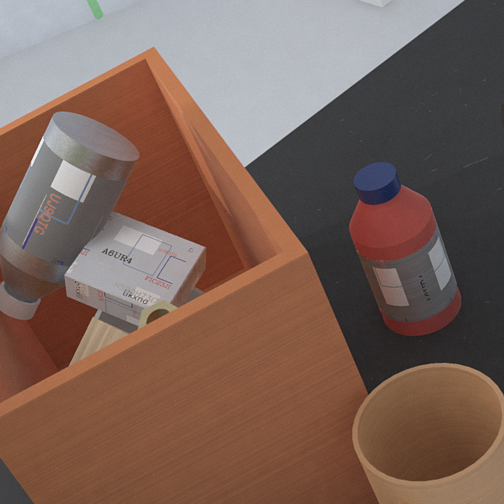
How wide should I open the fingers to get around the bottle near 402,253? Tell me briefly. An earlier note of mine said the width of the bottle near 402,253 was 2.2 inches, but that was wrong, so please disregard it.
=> That'd be about 2.3 inches.
